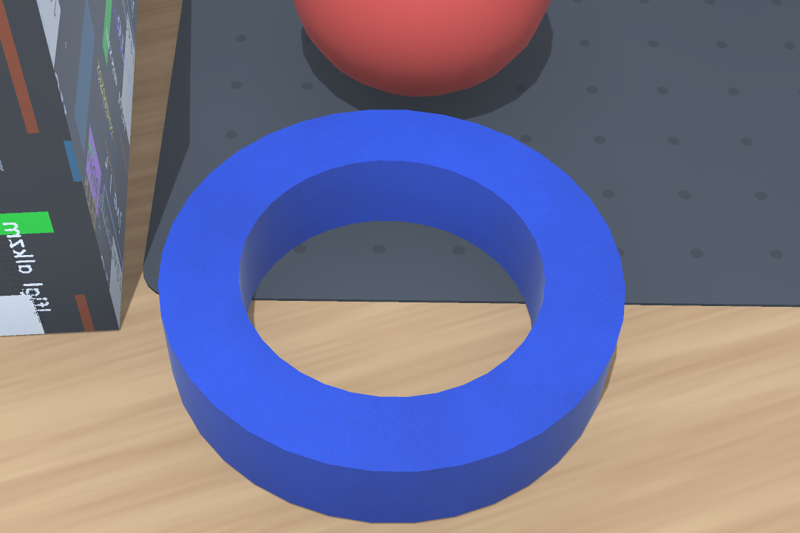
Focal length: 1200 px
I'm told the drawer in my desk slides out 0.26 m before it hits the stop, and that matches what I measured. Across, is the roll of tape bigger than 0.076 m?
Yes.
